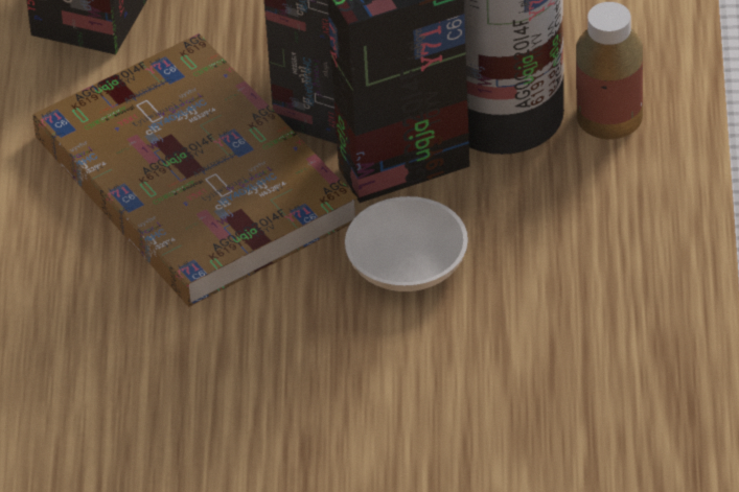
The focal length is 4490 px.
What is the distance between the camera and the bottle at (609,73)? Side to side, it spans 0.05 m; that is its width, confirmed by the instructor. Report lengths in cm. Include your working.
True size = 5.0 cm (as stated)
Edge pixels: (576, 70), (642, 70)
Size in the image = 642 - 576 = 66 px
Distance from the camera = focal length * true size / size in the image = 4490 * 5.0 / 66 = 340.2 cm
